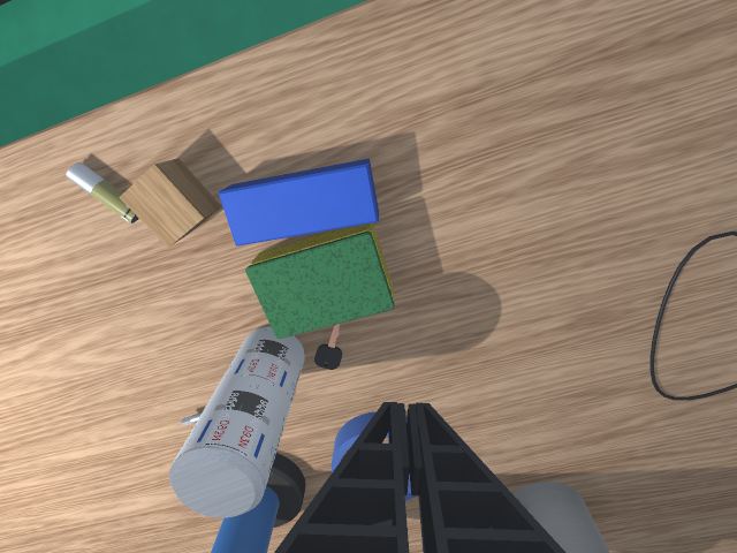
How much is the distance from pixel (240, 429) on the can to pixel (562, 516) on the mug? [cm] 30.8 cm
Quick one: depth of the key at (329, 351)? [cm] 33.7 cm
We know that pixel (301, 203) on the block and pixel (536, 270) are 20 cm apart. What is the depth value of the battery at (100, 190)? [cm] 30.6 cm
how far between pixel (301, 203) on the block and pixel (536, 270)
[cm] 20 cm
